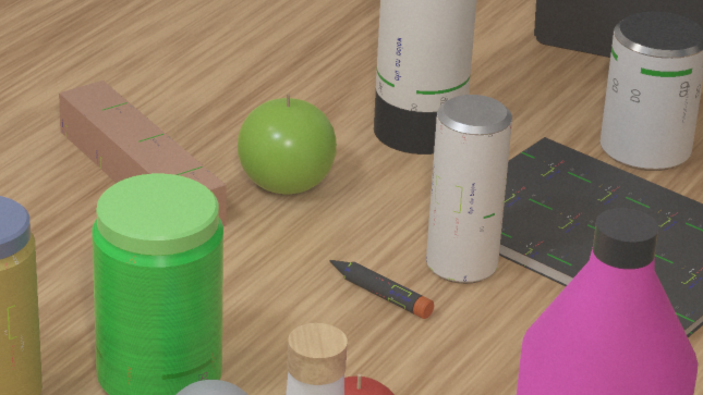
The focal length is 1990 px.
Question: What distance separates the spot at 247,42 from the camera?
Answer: It's 176.7 cm away.

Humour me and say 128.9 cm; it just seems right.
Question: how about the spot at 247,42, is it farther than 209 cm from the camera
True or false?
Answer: false

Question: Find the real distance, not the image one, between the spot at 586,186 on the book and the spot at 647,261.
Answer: Just about 60.2 cm.

